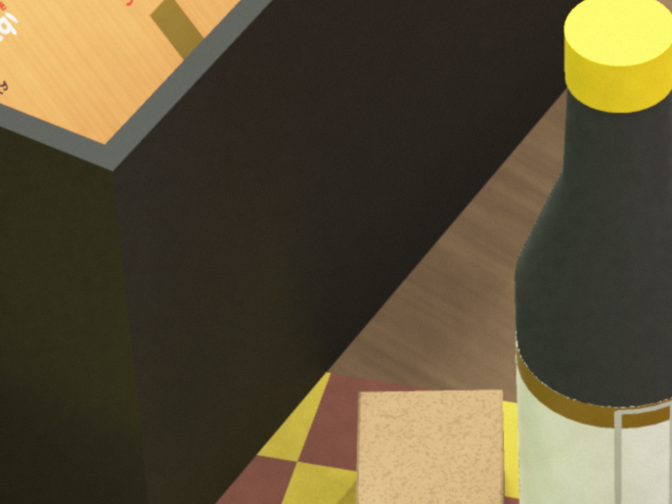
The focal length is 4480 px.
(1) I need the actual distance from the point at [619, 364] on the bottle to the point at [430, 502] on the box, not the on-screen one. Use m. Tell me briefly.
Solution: Estimated: 0.12 m.
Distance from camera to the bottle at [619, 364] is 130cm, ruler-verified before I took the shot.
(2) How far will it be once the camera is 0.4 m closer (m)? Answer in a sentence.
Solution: Going by the figure you gave, it's 0.9 m.
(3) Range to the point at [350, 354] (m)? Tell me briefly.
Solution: 1.5 m from the camera.
